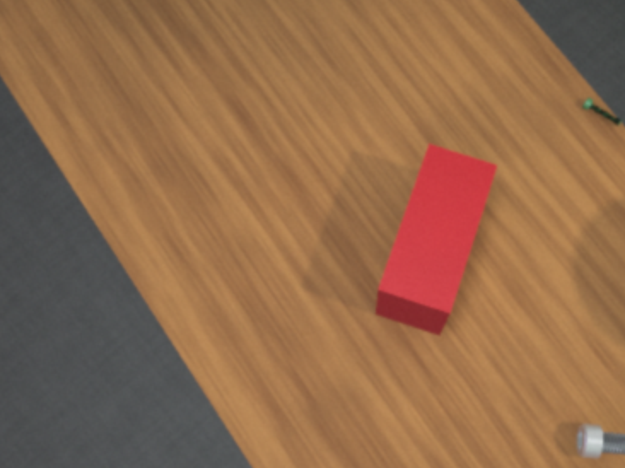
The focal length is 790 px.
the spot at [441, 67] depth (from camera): 433 mm
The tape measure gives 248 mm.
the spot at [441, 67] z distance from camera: 248 mm
